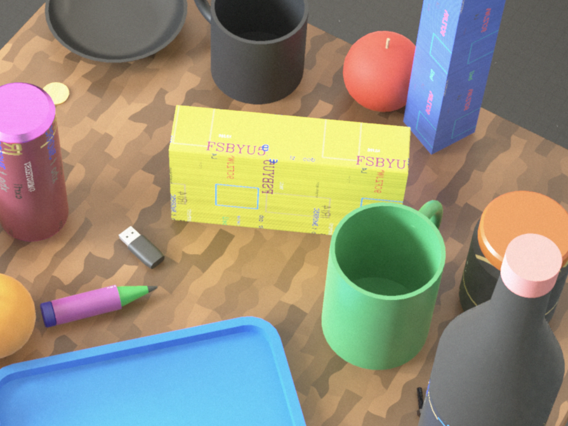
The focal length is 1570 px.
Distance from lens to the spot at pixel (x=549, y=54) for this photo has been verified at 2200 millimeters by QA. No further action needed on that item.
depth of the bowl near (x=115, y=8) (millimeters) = 1333
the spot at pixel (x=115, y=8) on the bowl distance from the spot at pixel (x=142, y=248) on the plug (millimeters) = 246
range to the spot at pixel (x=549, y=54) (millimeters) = 2200
